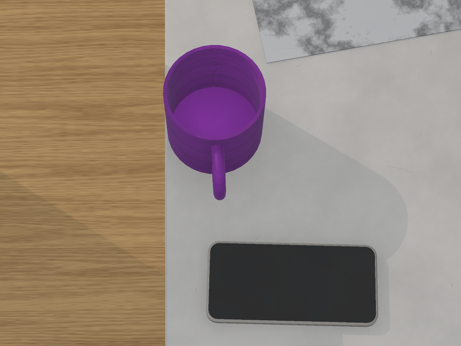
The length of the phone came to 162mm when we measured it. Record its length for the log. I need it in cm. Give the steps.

Real size = 16.2 cm (from the question)
Answer: 16.2 cm
